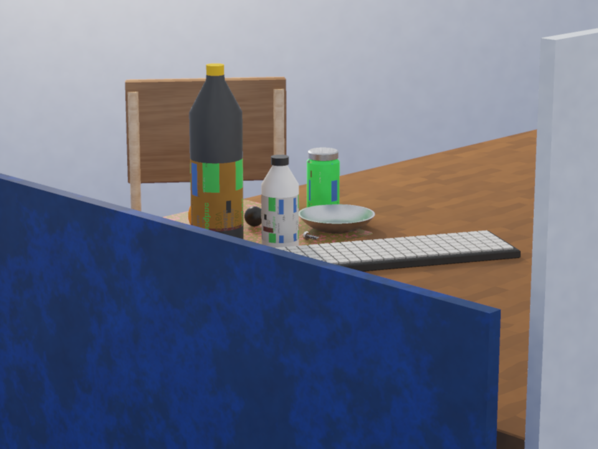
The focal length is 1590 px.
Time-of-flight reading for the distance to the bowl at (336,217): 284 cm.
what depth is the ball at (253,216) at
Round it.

Approx. 279 cm

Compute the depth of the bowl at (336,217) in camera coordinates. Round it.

284 cm

